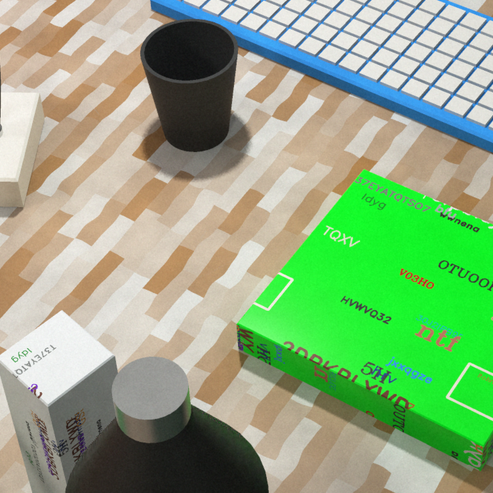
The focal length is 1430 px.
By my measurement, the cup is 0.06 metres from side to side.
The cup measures 0.06 metres across.
